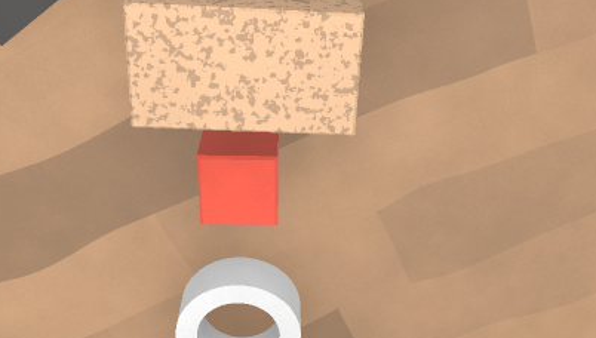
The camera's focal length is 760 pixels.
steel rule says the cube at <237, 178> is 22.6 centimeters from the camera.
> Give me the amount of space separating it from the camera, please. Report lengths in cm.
22.6 centimeters
